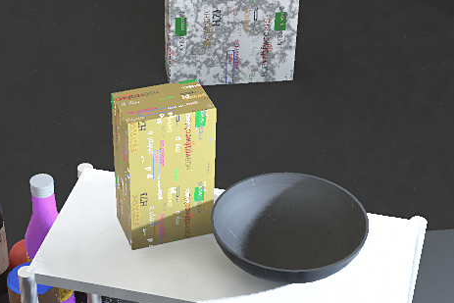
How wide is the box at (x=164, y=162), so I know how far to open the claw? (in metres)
0.105 m
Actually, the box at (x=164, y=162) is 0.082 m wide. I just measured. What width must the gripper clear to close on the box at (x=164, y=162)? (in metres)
0.082 m
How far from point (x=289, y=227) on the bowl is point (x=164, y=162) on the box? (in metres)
0.138 m
